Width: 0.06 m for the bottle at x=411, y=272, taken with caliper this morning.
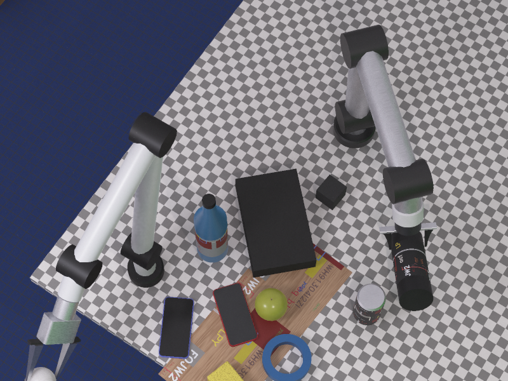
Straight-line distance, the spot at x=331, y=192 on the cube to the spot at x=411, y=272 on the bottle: 0.27 m.
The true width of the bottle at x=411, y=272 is 0.06 m.
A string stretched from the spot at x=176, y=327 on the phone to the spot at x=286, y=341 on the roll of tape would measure 0.21 m.
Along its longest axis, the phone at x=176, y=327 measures 0.12 m.
